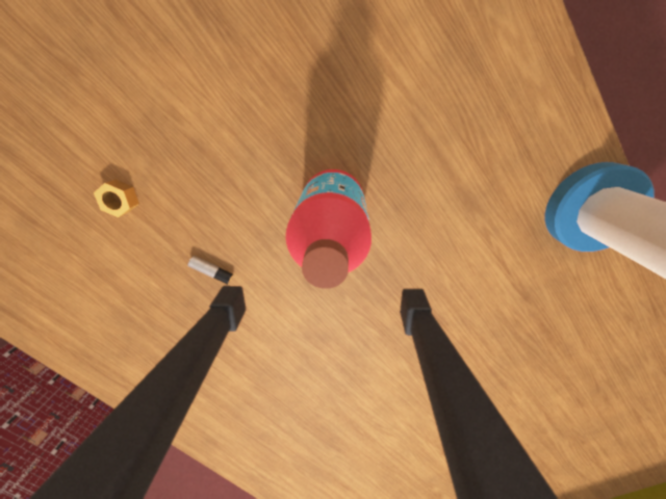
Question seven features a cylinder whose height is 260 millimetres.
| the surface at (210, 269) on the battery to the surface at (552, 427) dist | 556 millimetres. |
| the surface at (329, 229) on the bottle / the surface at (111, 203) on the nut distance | 267 millimetres. |
